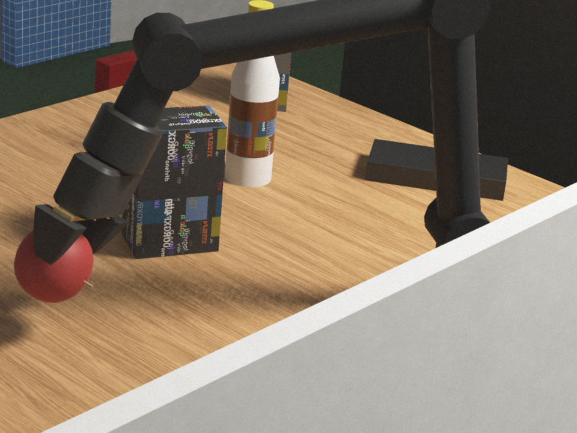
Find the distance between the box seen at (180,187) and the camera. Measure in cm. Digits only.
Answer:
150.6
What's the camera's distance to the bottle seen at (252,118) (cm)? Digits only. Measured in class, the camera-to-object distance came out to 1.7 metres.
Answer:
170
